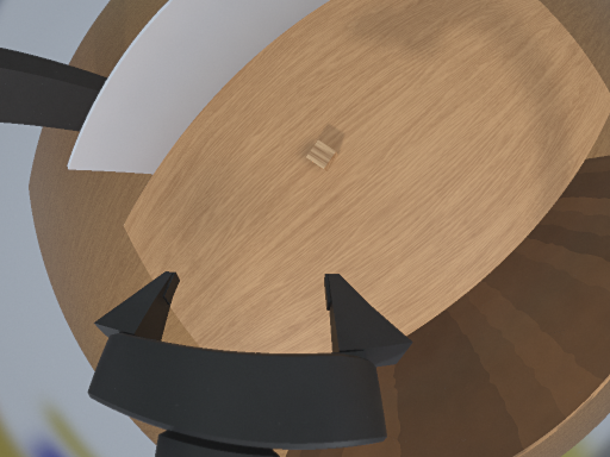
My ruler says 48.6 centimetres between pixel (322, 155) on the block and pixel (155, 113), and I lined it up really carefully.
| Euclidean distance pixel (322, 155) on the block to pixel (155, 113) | 48.6 centimetres. |
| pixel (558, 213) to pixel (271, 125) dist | 68.4 centimetres. |
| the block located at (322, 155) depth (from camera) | 29 centimetres. |
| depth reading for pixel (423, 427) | 24.5 centimetres. |
